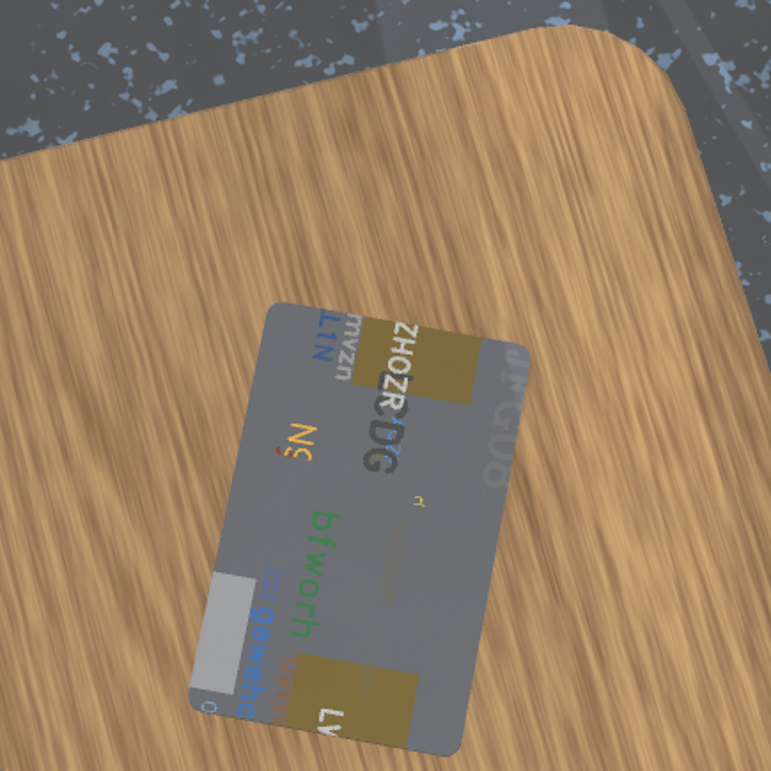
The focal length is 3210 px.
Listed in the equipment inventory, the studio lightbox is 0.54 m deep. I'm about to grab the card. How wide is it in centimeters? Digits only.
5.4
